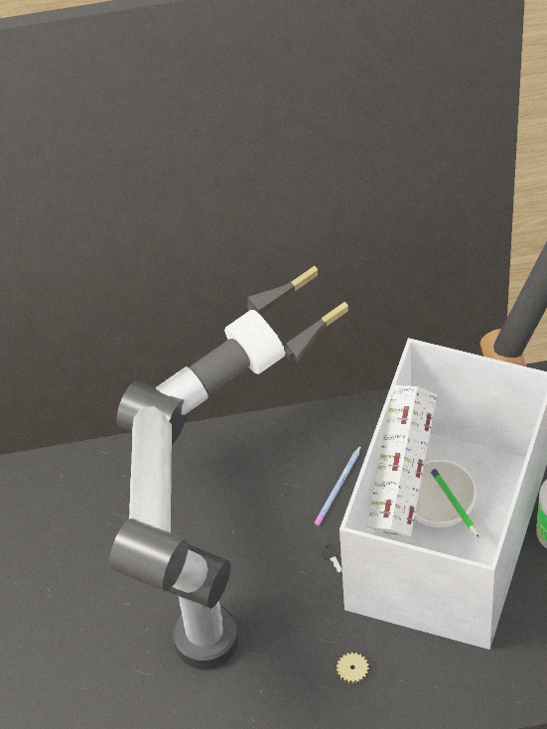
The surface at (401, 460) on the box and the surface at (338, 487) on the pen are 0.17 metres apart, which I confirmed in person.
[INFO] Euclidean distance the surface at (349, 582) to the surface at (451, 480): 0.18 metres
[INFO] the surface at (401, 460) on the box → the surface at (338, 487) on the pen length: 0.17 metres
